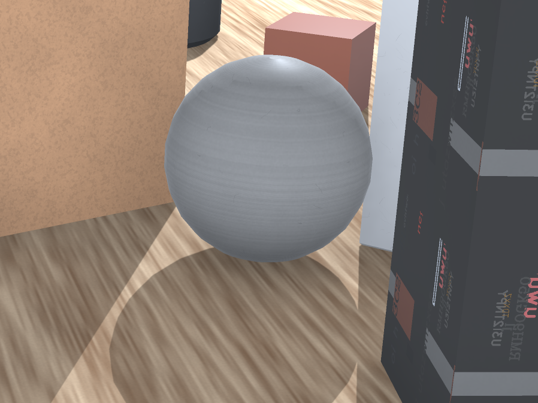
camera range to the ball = 40.4 cm
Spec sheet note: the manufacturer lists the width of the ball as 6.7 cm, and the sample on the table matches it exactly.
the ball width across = 6.7 cm
